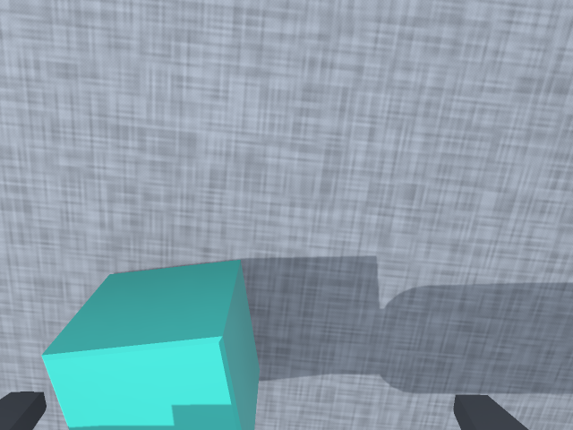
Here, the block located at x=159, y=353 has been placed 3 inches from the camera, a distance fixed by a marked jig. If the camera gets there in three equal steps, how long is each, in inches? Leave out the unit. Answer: 1
